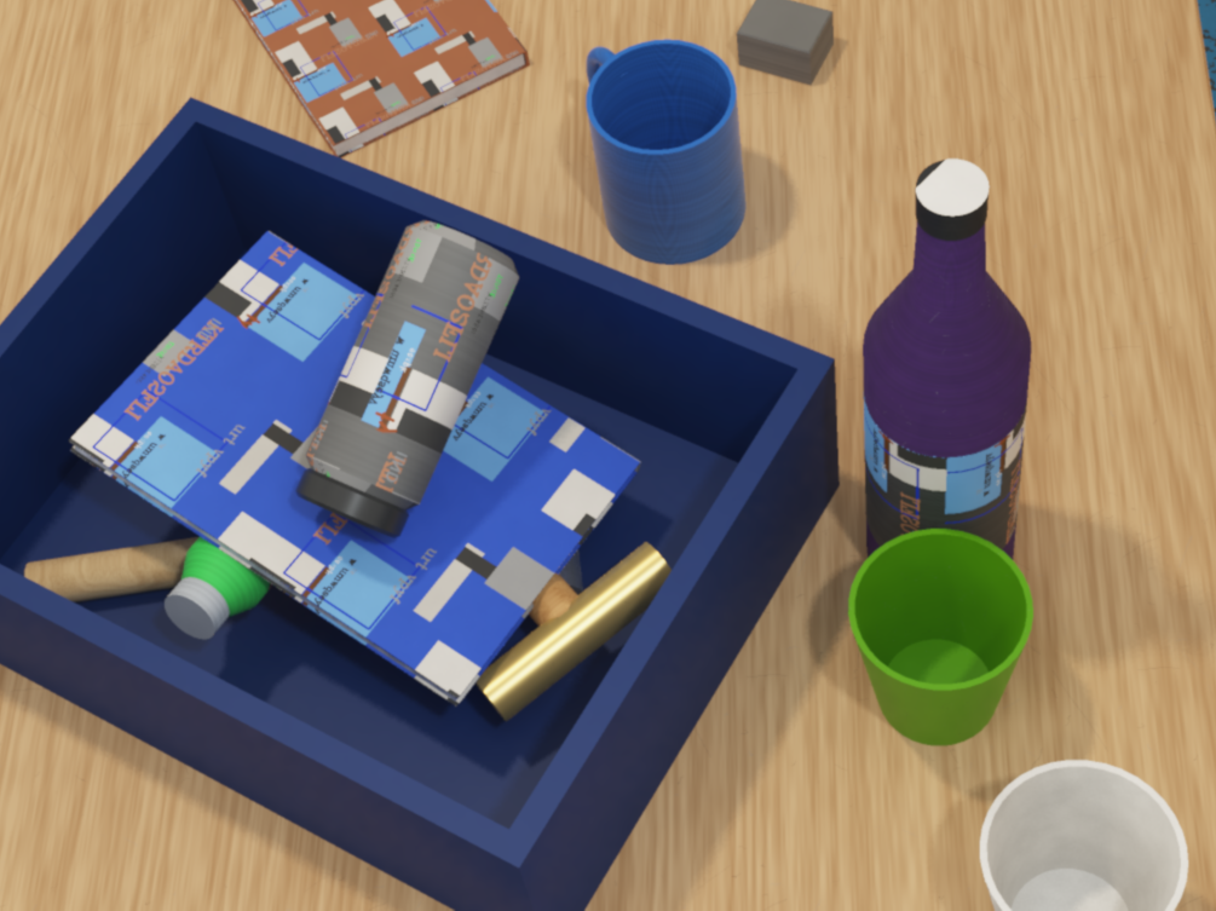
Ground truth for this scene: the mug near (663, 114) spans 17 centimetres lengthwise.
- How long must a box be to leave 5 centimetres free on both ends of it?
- That comes to 27 centimetres.
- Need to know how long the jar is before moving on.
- 20 centimetres end to end.
